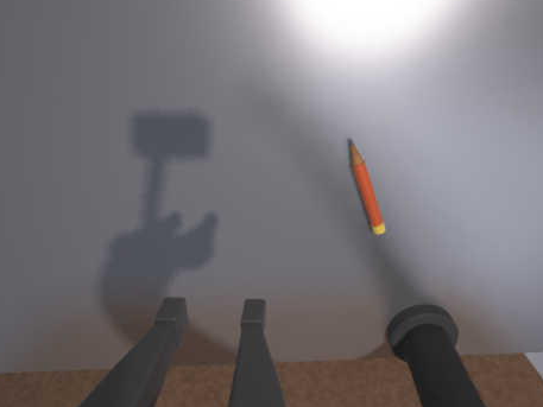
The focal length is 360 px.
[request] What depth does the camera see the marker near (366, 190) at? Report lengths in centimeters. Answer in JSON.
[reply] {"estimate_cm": 38}
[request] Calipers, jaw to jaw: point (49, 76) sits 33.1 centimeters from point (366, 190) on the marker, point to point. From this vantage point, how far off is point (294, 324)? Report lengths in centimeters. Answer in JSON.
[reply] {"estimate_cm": 48}
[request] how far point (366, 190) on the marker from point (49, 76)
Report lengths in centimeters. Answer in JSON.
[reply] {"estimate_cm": 33.1}
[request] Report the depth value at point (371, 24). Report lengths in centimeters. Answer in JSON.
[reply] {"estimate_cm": 32.7}
